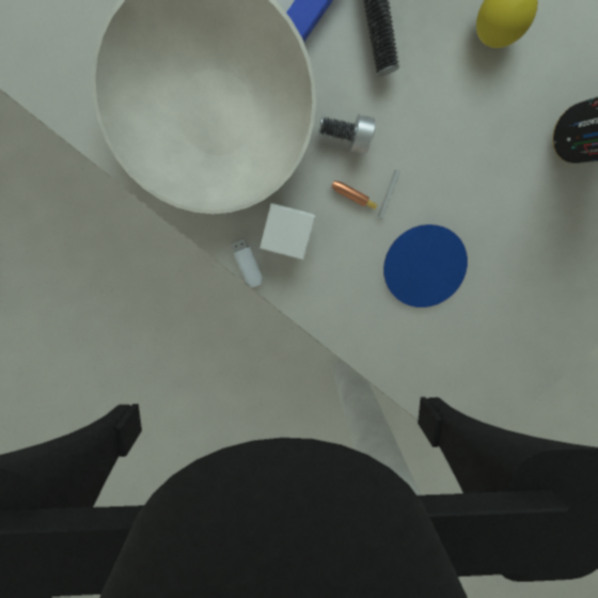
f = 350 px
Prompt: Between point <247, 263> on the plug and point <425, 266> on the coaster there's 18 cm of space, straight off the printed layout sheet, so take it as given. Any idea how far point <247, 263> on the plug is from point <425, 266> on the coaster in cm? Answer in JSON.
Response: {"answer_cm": 18}

